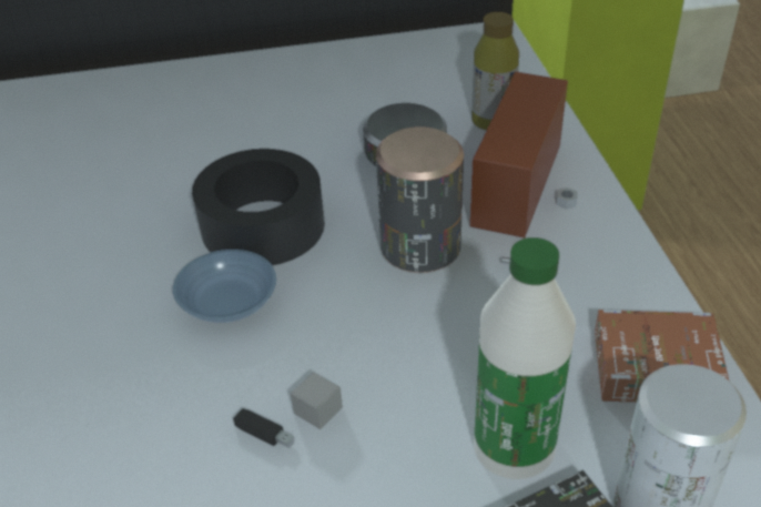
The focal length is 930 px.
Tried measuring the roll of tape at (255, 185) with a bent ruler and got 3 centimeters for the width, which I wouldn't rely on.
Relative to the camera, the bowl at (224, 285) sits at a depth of 82 centimeters.
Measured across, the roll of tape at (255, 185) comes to 11 centimeters.
